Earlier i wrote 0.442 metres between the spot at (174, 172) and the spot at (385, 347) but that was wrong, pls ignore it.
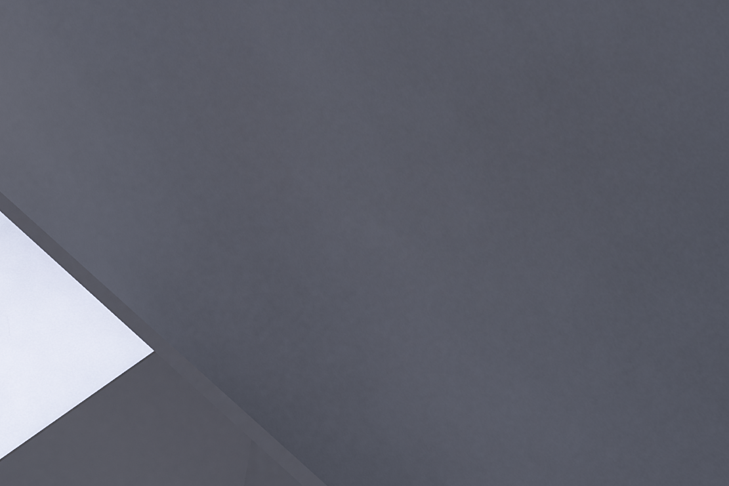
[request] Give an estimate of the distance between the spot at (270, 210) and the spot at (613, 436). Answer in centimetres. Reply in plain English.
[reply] From the spot at (270, 210) to the spot at (613, 436) it is 10.9 centimetres.
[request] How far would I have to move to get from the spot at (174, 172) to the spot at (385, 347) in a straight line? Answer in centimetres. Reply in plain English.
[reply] In the real scene, the spot at (174, 172) and the spot at (385, 347) are separated by 7.9 centimetres, point to point.
